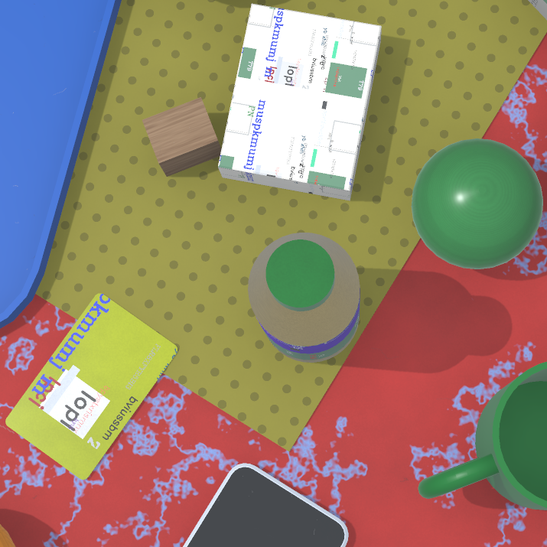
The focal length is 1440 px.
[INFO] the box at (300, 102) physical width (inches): 2.8
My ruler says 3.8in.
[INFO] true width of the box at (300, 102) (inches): 3.8
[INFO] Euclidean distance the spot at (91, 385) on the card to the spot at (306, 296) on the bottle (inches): 10
